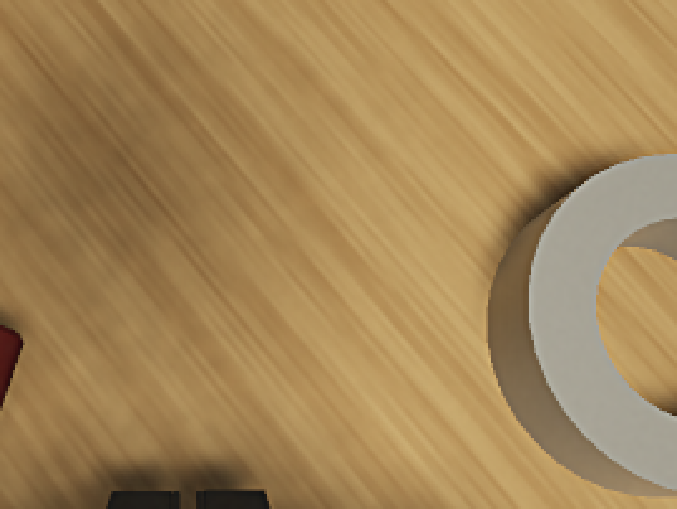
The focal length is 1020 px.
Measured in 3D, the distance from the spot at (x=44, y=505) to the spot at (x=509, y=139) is 10.3cm.
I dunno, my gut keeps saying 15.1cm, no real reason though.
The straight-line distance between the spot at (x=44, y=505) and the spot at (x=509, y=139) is 10.3cm.
